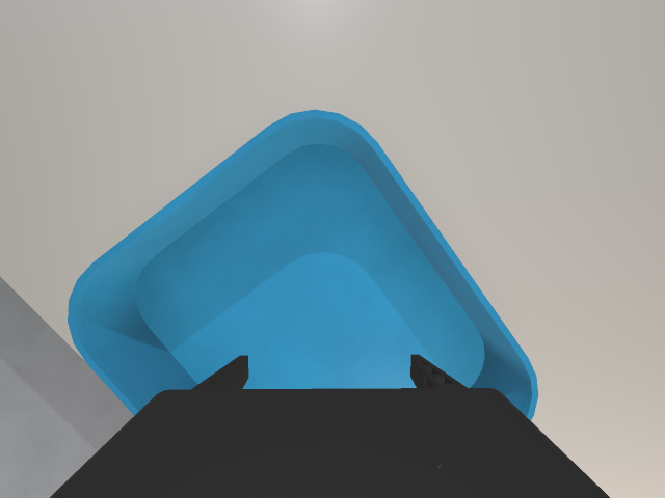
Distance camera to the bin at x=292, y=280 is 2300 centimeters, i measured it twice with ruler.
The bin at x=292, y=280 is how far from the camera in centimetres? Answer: It looks closer to 20.4 centimeters, so I'd double-check that 2300 centimeters.
